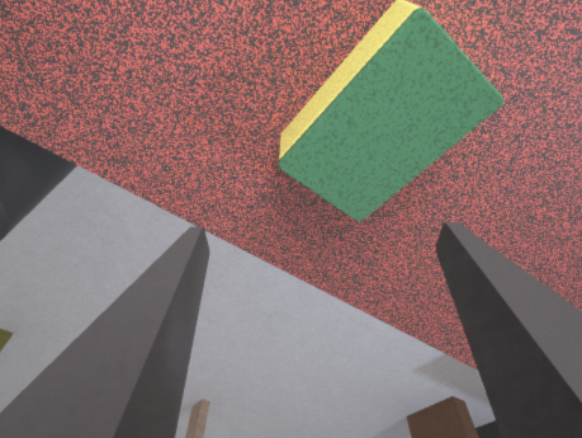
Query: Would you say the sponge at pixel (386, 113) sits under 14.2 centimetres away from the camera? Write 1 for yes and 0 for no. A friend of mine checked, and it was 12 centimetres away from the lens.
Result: 1.
